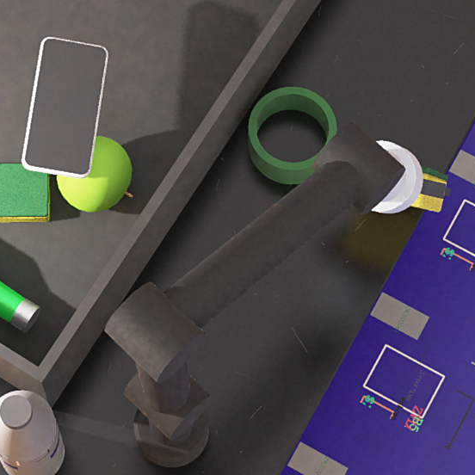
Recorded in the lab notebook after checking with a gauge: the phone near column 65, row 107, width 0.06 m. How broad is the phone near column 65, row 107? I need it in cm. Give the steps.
Physical size = 6.0 cm, as given
No estimate is needed, so the answer is 6.0 cm.
